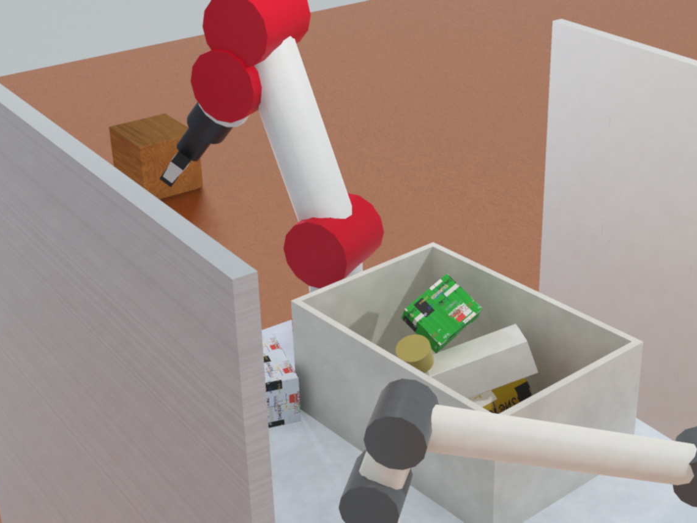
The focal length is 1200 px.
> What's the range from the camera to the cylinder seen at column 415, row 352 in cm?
~155.3 cm
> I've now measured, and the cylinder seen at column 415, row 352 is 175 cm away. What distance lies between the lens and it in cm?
175 cm
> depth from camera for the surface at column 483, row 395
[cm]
~177.7 cm
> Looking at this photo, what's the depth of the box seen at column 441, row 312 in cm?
~181.7 cm
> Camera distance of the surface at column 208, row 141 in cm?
~202 cm
